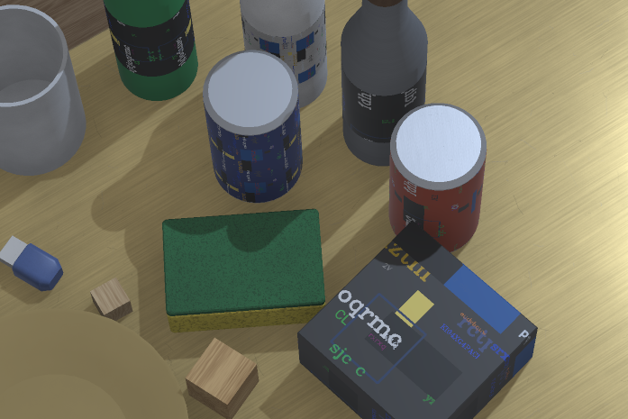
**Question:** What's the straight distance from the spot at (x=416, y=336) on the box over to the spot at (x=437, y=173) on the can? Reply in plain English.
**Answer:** That's roughly 0.11 m.

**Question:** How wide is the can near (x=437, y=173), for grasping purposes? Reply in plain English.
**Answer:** I'd estimate 0.06 m.

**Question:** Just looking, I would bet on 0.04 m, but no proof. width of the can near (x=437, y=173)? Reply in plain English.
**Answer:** roughly 0.06 m

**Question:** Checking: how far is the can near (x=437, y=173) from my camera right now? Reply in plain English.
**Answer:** 1.52 m.

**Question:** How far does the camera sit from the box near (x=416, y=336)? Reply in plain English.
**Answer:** The camera is 1.54 m from the box near (x=416, y=336).

